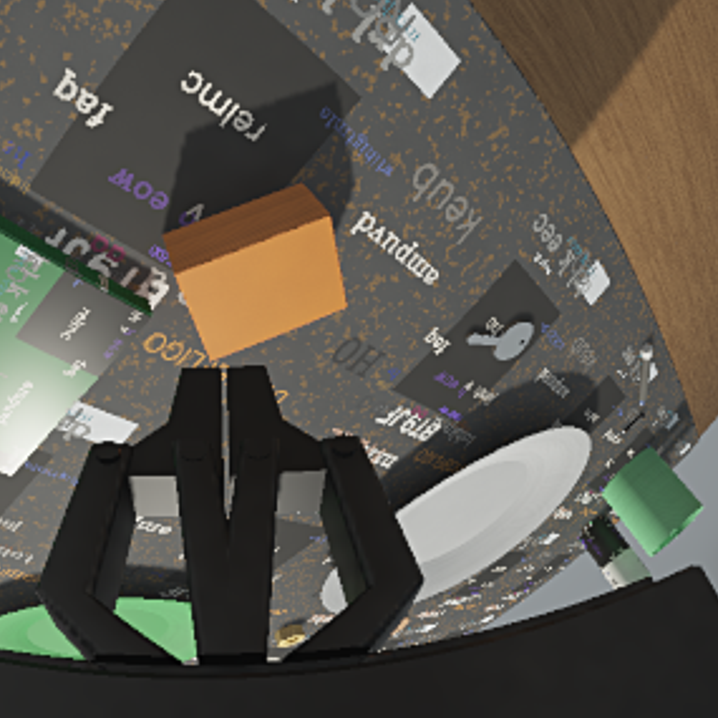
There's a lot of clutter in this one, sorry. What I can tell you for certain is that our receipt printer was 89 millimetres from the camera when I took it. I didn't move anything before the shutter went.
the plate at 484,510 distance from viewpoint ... 507 millimetres
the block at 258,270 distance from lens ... 189 millimetres
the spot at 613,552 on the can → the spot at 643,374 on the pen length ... 387 millimetres
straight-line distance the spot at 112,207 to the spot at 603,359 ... 386 millimetres
